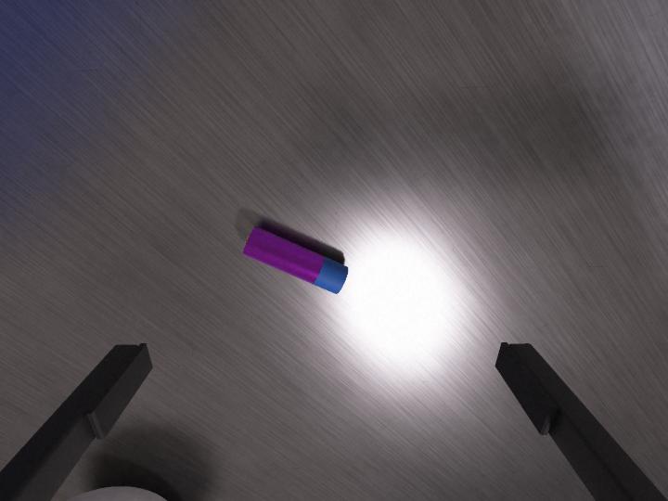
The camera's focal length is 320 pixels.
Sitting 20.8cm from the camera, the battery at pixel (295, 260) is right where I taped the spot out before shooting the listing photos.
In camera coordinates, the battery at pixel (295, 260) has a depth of 20.8cm.
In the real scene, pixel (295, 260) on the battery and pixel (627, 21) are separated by 23.3cm, point to point.
